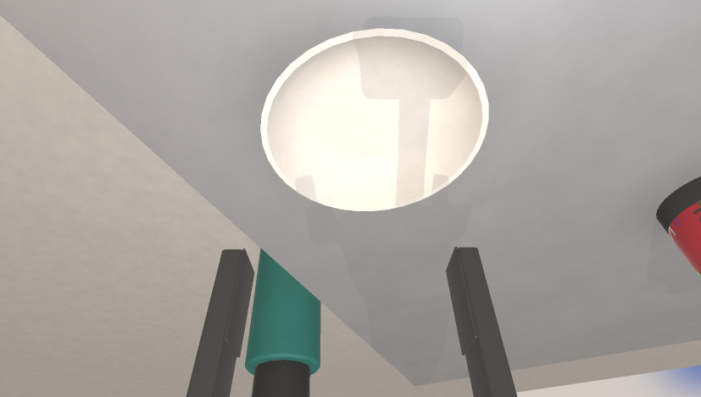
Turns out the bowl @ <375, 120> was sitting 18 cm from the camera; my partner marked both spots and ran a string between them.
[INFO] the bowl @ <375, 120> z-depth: 18 cm
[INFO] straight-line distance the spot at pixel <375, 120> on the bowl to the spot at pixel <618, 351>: 49 cm
